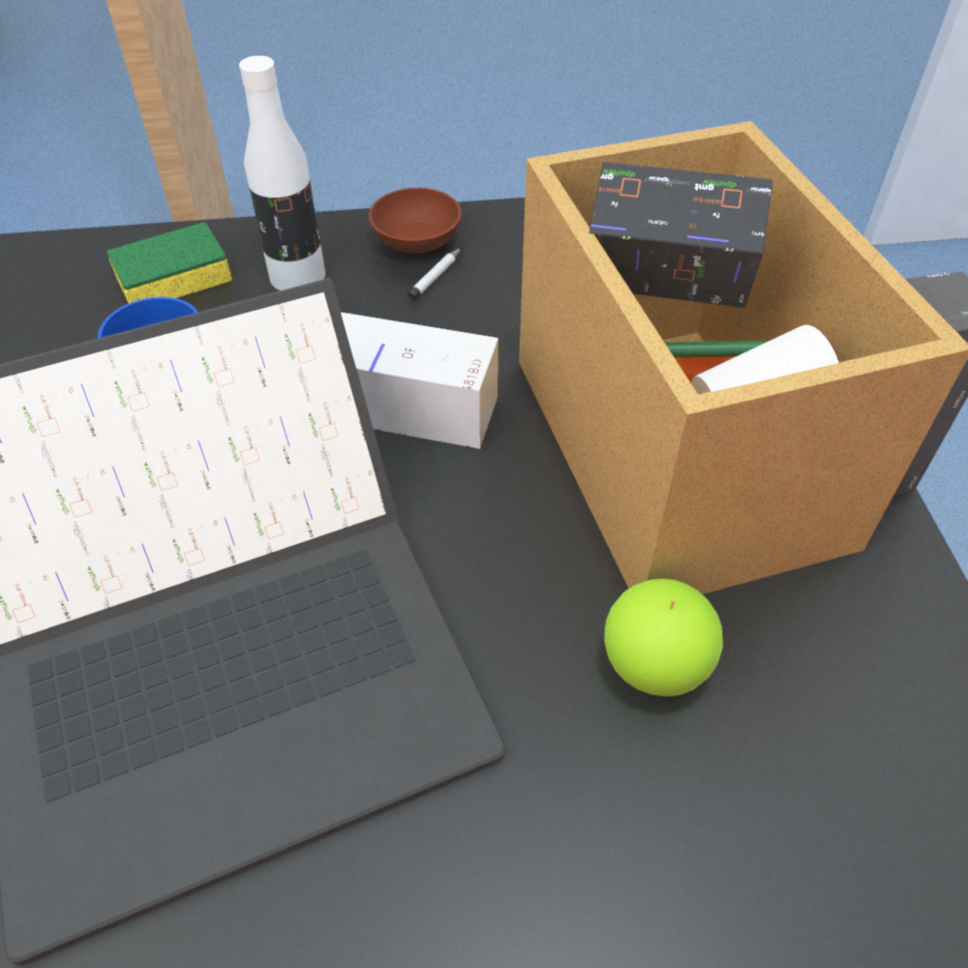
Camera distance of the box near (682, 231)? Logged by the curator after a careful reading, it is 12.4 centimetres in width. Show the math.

True size = 12.4 cm, as given
Endpoints: (591, 222), (764, 244)
Size in the image = √((764 − 591)² + (244 − 222)²) = 174 px
Focal length ≈ 910 px
Distance = focal length × true size / size in the image = 910 × 12.4 / 174 = 64.9 cm
